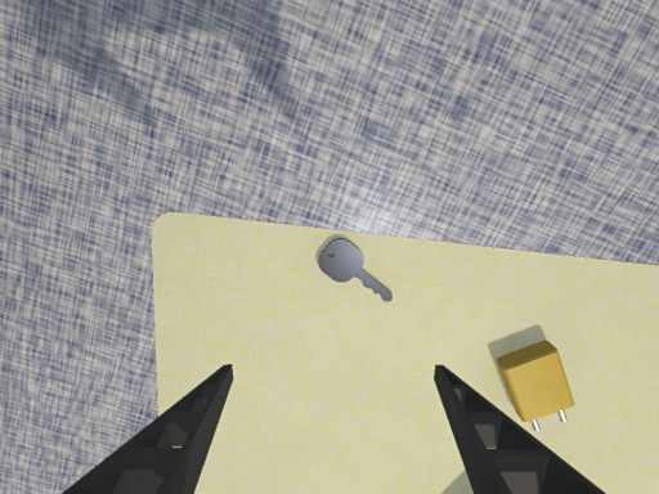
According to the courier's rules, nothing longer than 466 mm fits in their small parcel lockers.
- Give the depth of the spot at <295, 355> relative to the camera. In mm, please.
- 233 mm
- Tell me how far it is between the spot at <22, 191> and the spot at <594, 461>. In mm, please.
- 433 mm
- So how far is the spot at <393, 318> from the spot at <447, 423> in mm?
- 96 mm
